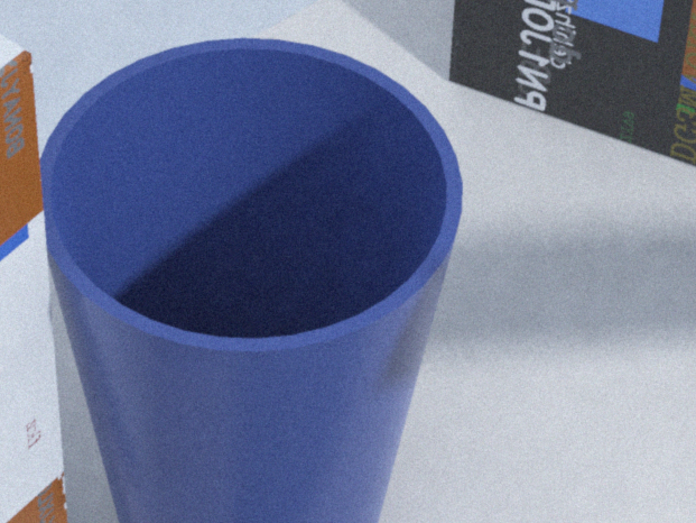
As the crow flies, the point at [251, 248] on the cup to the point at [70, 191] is 5.6cm.
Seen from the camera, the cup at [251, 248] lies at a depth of 60.8cm.
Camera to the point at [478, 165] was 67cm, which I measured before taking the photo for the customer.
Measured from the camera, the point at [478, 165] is 67cm away.
